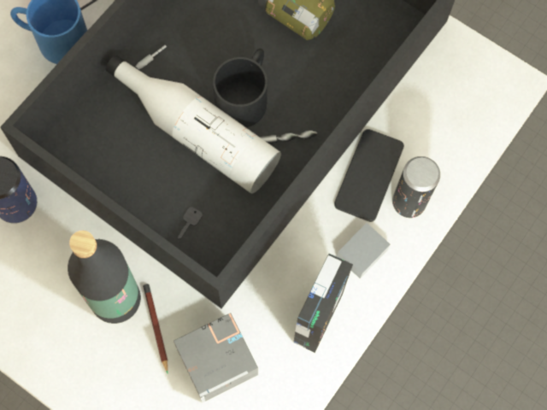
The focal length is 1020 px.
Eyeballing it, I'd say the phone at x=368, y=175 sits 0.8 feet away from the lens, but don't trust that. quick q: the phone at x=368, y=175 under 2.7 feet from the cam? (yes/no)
no
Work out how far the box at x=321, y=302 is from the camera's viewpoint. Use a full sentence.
The range from the camera to the box at x=321, y=302 is 4.4 feet.
